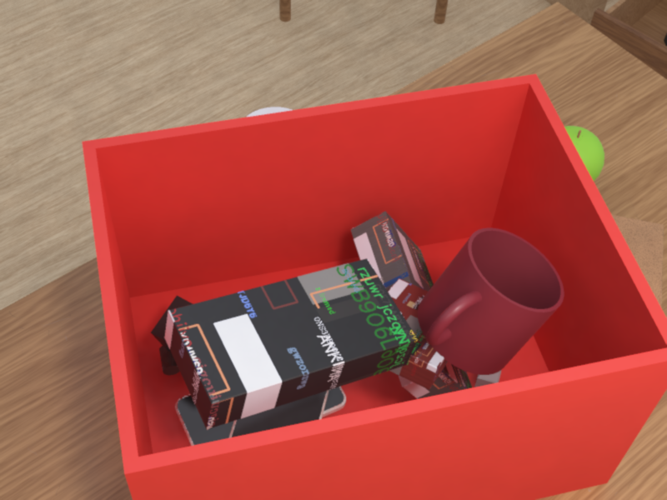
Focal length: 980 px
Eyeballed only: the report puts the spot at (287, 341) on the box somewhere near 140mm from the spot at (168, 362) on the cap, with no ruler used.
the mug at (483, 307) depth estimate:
749mm
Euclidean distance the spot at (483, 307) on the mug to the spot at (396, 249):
171mm
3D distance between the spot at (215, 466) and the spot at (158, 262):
328mm
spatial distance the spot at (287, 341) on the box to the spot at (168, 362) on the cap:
224mm
